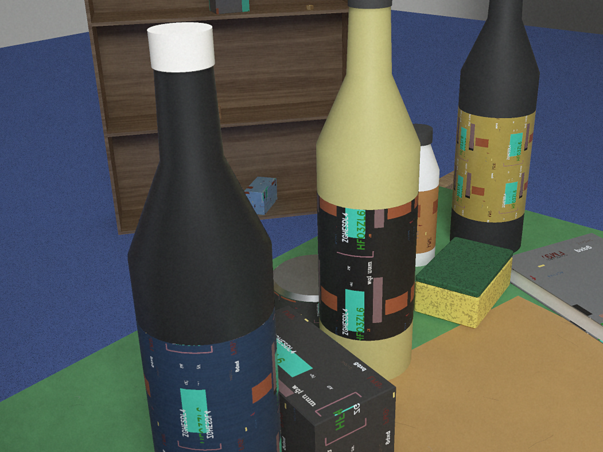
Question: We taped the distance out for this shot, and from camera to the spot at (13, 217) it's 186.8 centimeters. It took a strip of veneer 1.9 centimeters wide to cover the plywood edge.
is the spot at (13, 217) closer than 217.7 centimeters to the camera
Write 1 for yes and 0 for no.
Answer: 1

